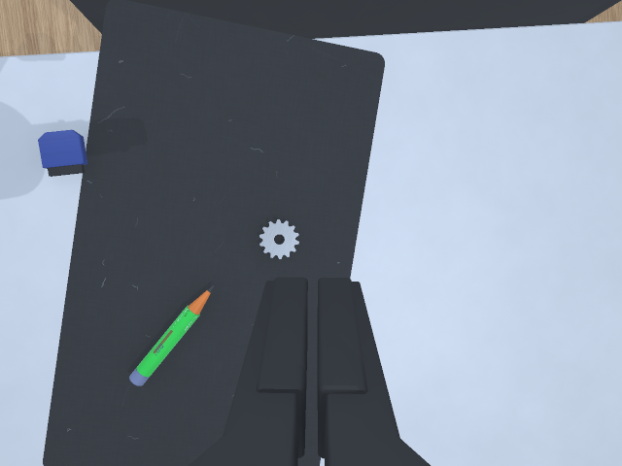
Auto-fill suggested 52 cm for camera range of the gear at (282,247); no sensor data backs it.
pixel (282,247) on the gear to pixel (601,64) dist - 40.5 cm
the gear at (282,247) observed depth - 39.4 cm
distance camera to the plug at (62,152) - 36.7 cm
